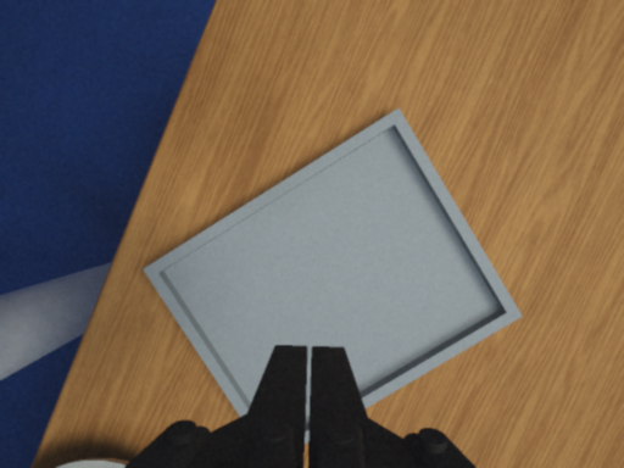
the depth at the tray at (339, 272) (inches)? 10.8
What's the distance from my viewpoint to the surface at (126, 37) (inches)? 40.5
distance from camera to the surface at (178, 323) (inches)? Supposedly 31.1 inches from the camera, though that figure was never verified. 11
